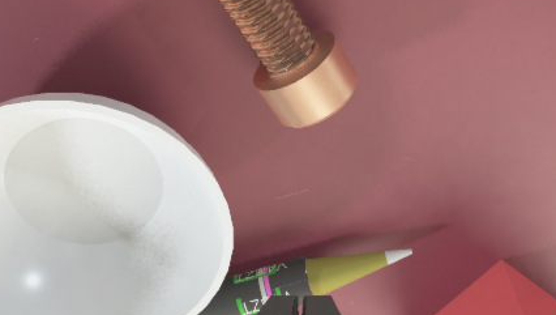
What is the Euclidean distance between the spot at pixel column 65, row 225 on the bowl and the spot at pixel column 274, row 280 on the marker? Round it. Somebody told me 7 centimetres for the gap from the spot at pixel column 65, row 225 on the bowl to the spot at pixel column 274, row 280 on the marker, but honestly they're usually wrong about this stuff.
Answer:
About 8 centimetres
